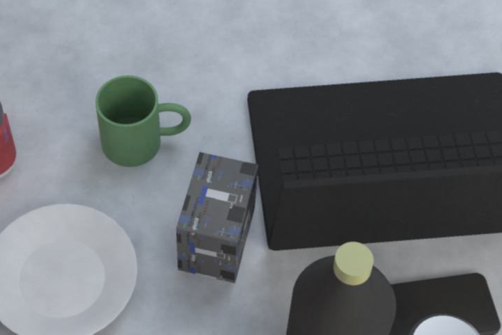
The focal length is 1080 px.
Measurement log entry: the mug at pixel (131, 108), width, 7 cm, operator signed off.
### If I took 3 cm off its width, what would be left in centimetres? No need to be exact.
4

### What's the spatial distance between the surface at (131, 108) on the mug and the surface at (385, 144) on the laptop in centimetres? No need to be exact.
24

